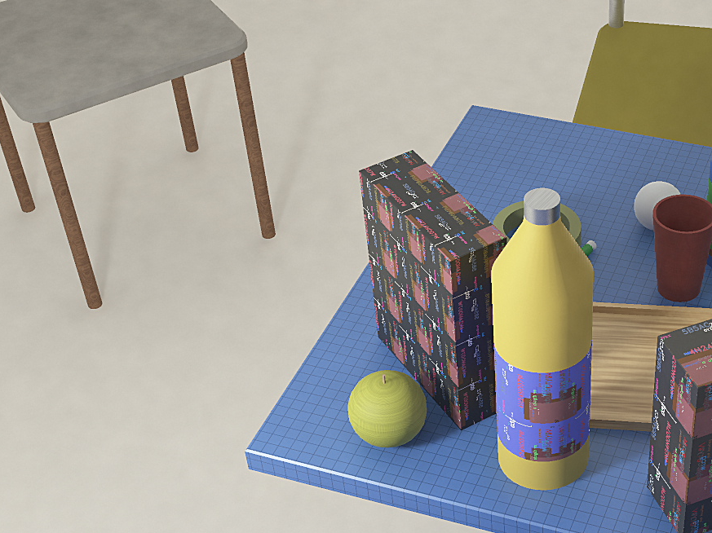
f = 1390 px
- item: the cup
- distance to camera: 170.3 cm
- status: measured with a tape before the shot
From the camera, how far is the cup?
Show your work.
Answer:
Distance ≈ 170.3 cm (as stated)
So the depth is 170.3 cm.
